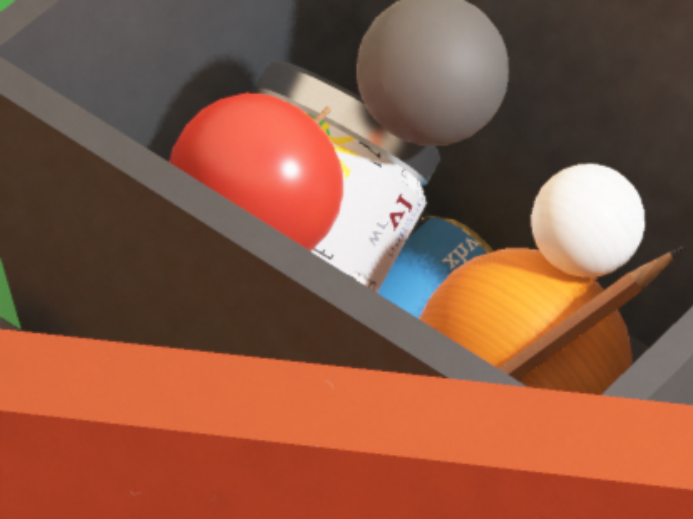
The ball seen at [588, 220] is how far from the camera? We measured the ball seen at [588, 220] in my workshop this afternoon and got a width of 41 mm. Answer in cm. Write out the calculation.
True span ~ 4.1 cm (your figure)
Opposite edges: (548, 260), (627, 181)
Apparent span = sqrt((627 - 548)**2 + (260 - 181)**2) = 112 px
Focal length ~ 3030 px
Distance from the camera = focal length * true span / apparent span = 3030 * 4.1 / 112 = 110.9 cm
